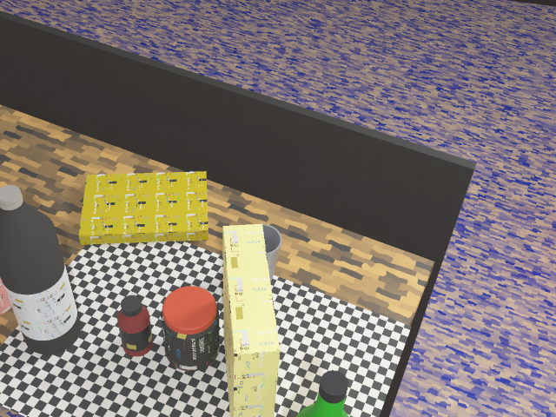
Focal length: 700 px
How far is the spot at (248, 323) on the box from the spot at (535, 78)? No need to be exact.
Approximately 289 cm.

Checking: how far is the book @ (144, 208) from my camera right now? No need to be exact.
It's 128 cm away.

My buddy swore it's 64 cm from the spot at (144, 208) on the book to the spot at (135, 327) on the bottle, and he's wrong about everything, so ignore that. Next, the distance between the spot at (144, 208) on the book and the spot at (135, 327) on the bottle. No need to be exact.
Somewhere around 30 cm.

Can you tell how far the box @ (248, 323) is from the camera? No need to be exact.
About 82 cm from the camera.

